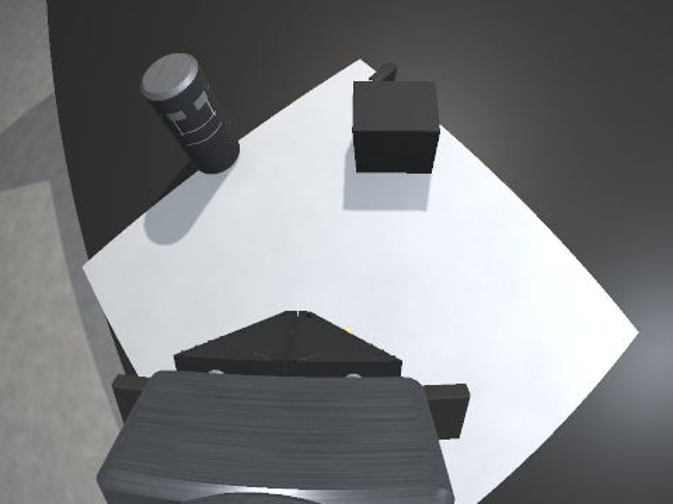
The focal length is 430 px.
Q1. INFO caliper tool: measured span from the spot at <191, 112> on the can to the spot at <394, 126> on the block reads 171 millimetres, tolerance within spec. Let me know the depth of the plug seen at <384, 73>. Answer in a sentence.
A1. The plug seen at <384, 73> is at a depth of 438 millimetres.

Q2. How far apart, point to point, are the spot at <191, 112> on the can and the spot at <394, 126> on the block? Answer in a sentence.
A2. The segment joining the spot at <191, 112> on the can and the spot at <394, 126> on the block has a length of 171 millimetres.

